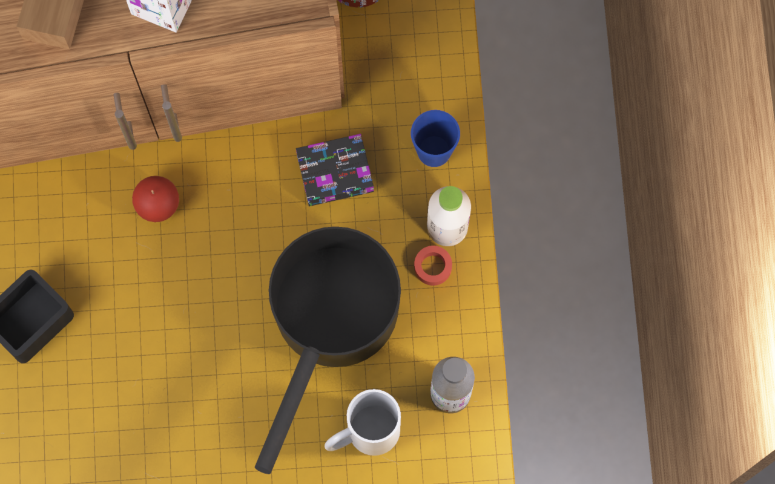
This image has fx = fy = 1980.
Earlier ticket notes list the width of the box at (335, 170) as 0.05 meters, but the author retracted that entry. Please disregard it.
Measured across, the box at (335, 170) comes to 0.09 meters.
